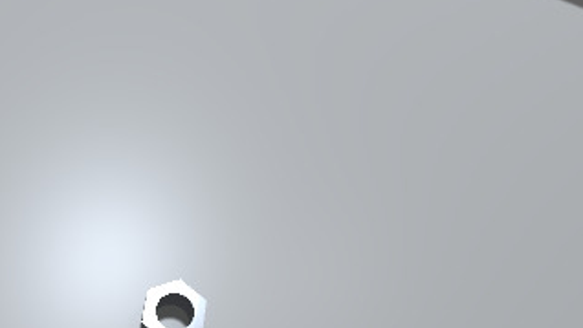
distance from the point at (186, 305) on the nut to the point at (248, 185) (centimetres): 9.8
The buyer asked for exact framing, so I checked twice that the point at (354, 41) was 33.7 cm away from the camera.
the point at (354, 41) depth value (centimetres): 33.7
